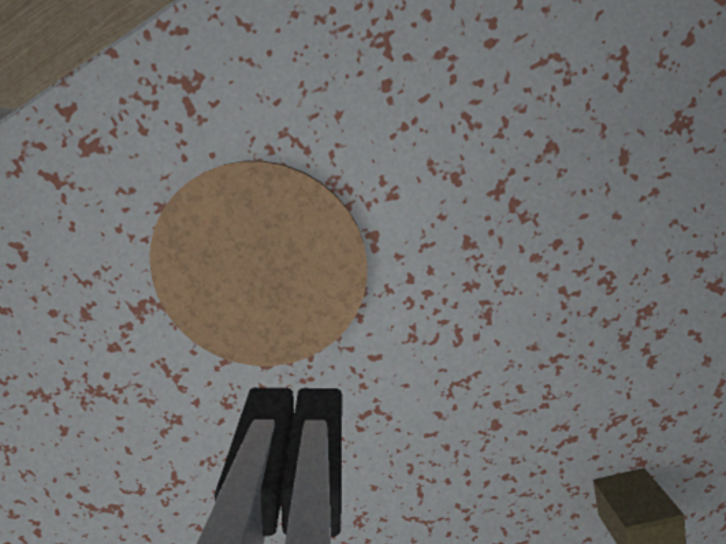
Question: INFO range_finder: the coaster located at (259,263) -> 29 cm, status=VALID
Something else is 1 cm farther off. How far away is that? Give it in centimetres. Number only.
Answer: 30

